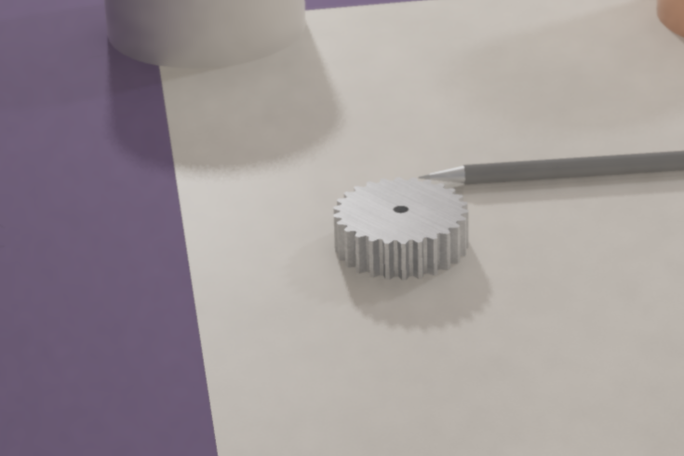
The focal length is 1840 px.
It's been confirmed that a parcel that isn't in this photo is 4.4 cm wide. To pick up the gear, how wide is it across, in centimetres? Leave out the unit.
4.8
